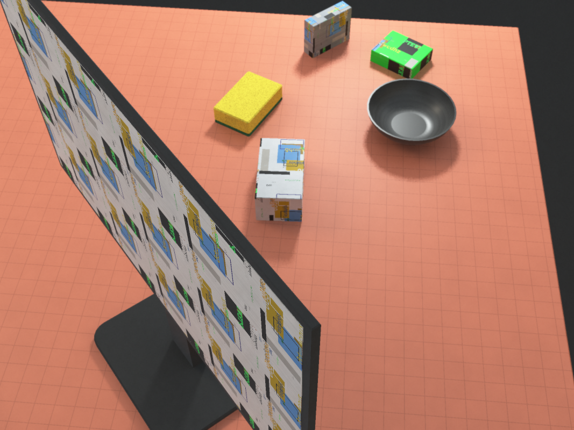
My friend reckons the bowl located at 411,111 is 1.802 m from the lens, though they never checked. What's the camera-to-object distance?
In camera coordinates, the bowl located at 411,111 has a depth of 1.329 m.
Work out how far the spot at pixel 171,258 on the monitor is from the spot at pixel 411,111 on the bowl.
The vector from the spot at pixel 171,258 on the monitor to the spot at pixel 411,111 on the bowl has a length of 0.715 m.
